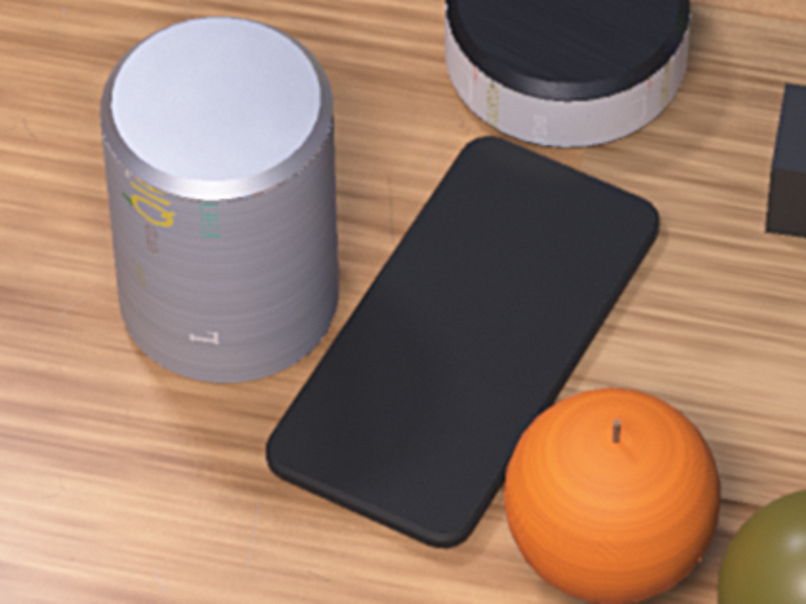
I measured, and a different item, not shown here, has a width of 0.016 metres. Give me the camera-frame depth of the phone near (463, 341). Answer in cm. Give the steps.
Real size: about 7.6 cm
Opposite edges: (372, 282), (557, 398)
Size in pixels = sqrt((557 - 372)^2 + (398 - 282)^2) = 218 px
Focal length: about 4400 px
Distance = focal length * real size / size in pixels = 4400 * 7.6 / 218 = 153.4 cm
